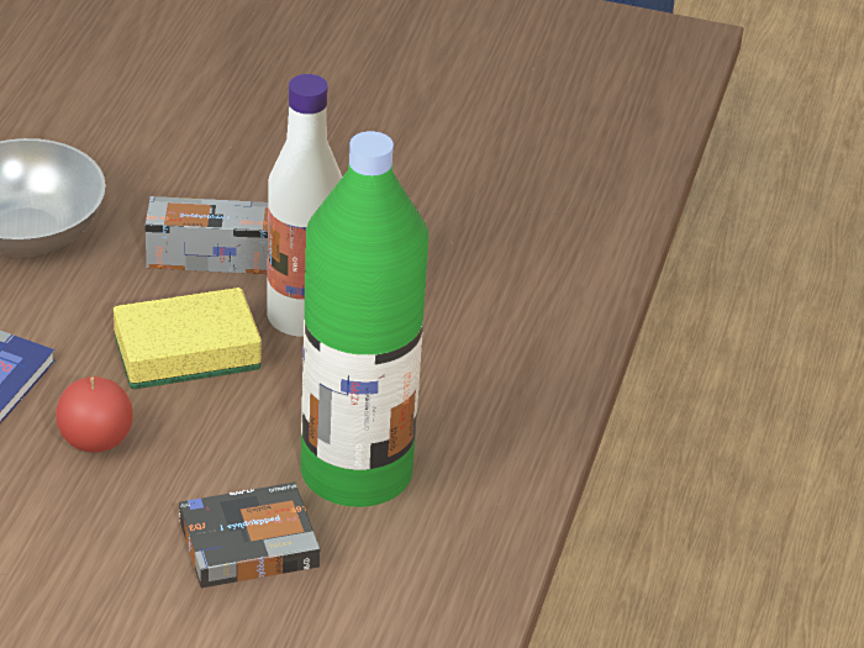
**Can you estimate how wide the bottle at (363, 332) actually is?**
roughly 0.3 ft

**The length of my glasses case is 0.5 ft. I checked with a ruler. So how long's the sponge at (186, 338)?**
roughly 0.4 ft

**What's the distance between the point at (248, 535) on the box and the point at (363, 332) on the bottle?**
roughly 0.6 ft

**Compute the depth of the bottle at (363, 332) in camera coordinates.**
roughly 5.6 ft

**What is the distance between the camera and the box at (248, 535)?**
roughly 5.8 ft

